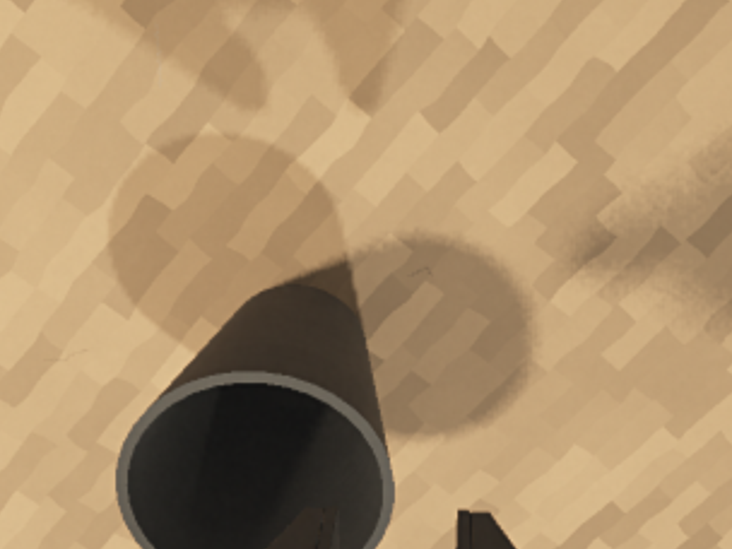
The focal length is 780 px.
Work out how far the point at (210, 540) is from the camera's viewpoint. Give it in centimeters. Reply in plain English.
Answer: Roughly 23.3 cm from the viewpoint.
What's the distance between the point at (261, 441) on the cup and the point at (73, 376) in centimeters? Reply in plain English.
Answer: The distance is about 7.5 cm.
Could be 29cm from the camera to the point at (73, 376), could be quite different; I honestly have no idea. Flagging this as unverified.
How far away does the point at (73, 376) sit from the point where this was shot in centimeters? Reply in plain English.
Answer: I'd estimate 29.5 cm.
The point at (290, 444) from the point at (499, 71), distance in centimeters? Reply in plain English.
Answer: I'd say 14.4 cm.
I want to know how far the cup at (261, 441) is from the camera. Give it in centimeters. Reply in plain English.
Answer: 27.3 cm.
